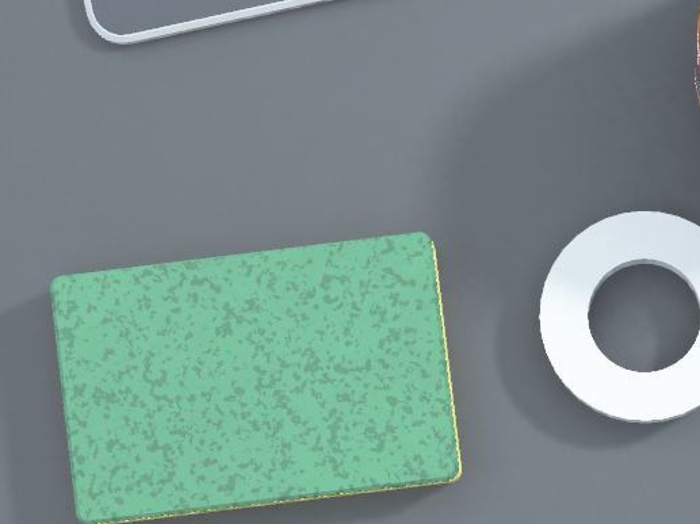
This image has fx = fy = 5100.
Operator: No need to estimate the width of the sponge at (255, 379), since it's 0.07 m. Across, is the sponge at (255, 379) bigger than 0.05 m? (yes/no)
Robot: Yes
